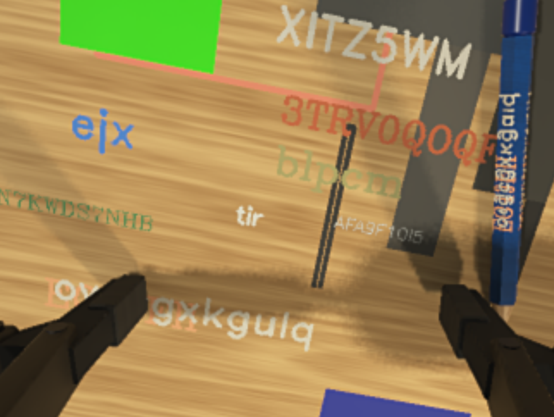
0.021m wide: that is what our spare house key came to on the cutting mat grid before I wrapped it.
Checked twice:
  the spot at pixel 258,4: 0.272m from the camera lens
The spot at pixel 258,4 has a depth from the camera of 0.272m.
